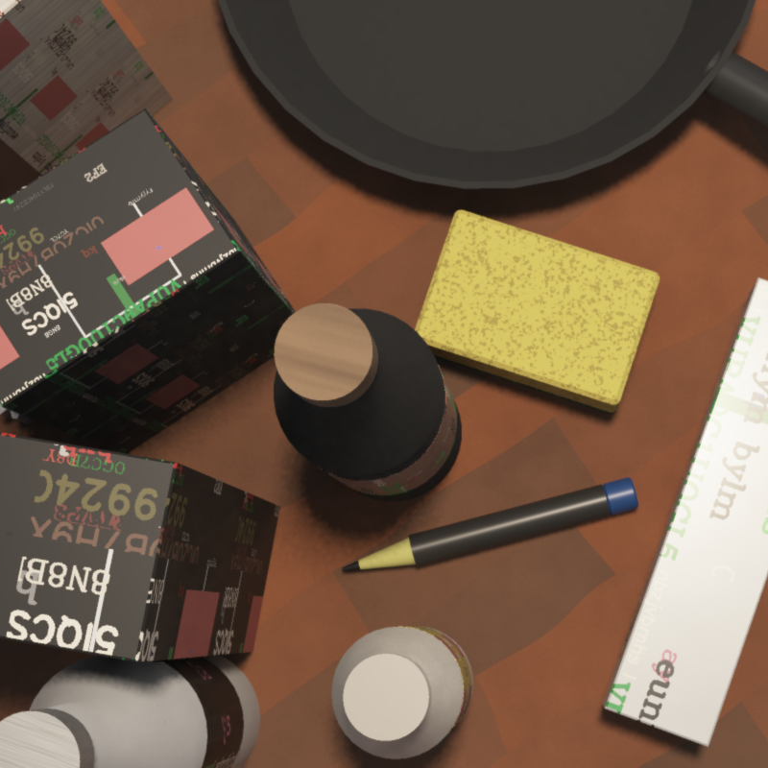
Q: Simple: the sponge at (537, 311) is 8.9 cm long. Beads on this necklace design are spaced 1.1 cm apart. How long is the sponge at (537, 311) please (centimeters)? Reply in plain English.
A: The overall length of the sponge at (537, 311) works out to 8.9 cm.
